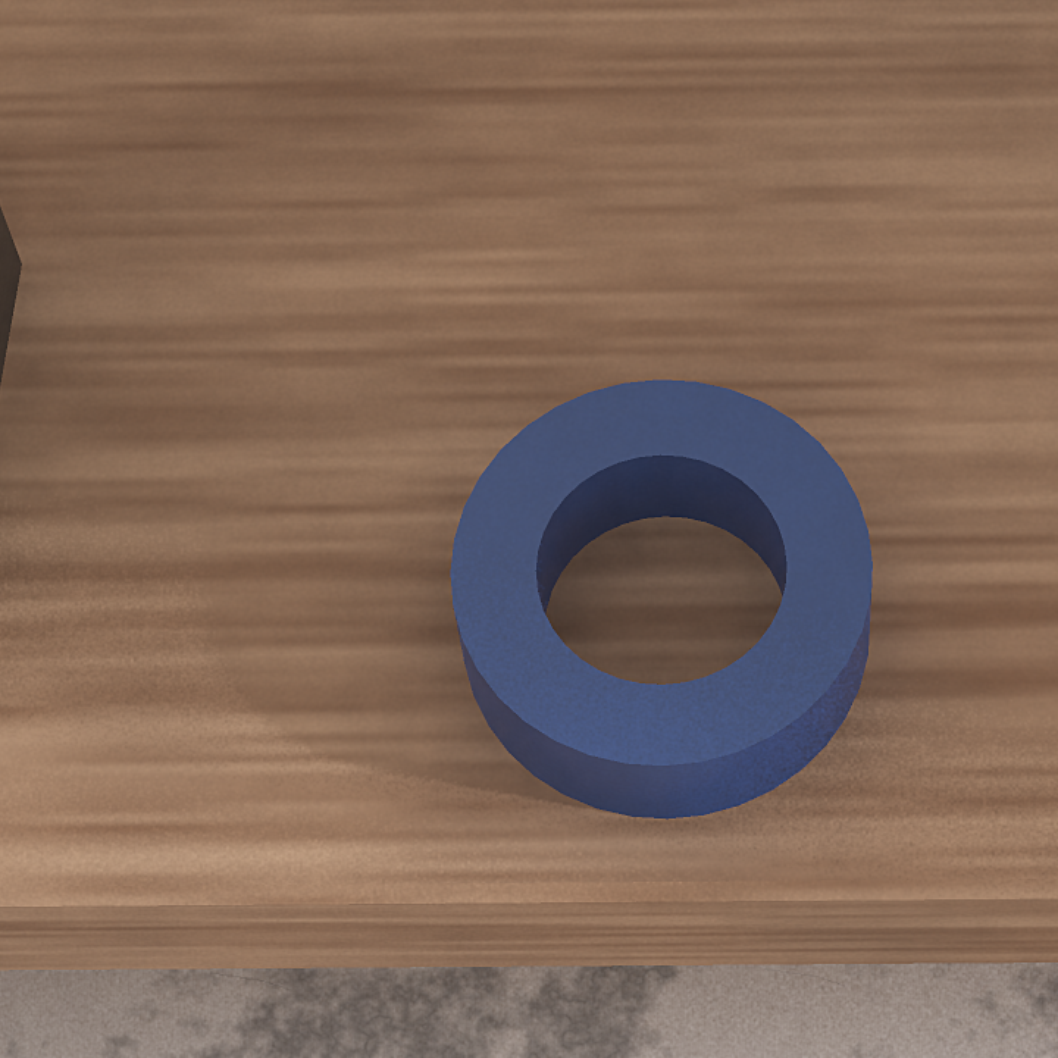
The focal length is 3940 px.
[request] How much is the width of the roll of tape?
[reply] 2.1 in
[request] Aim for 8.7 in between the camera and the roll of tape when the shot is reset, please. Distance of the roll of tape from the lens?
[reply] 20.2 in
